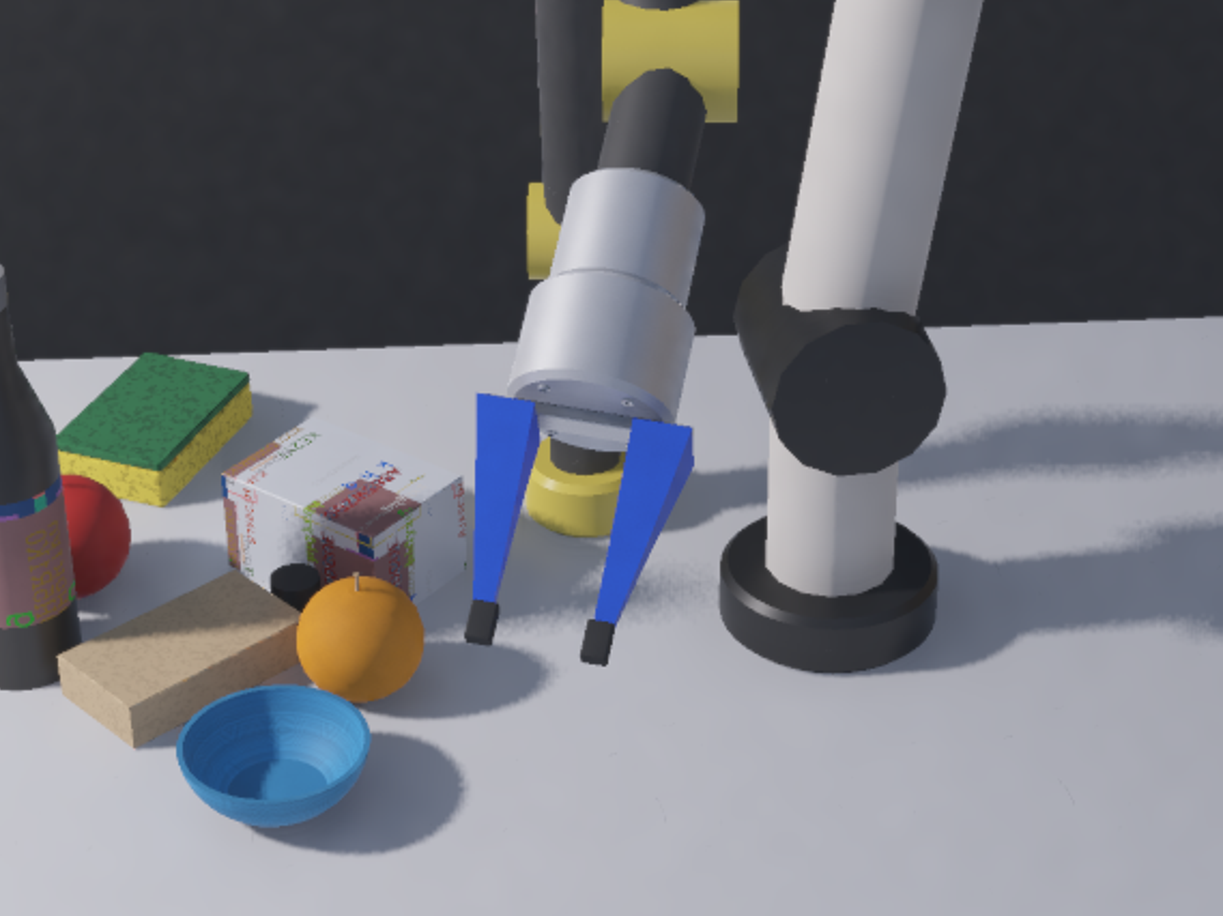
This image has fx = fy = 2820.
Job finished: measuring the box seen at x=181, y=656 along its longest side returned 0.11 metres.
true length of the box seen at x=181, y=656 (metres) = 0.11
